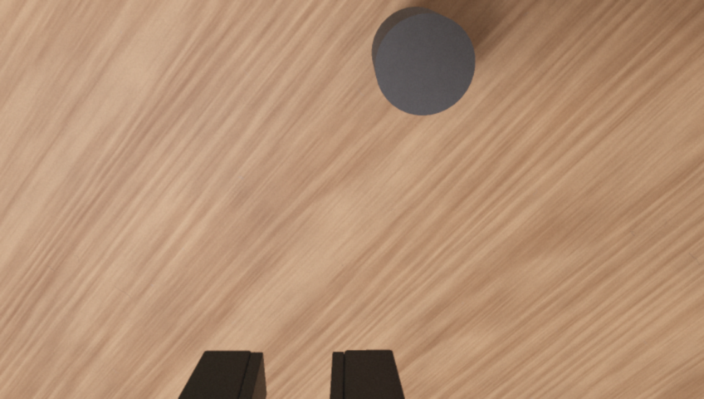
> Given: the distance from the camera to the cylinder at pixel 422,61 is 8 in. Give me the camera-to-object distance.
The distance from the camera to the cylinder at pixel 422,61 is 8 in.
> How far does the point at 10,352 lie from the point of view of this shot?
The point at 10,352 has a depth from the camera of 12 in.
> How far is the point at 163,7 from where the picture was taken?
The camera depth at the point at 163,7 is 9 in.
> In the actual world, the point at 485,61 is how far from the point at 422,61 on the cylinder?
The segment joining the point at 422,61 on the cylinder and the point at 485,61 has a length of 2 in.
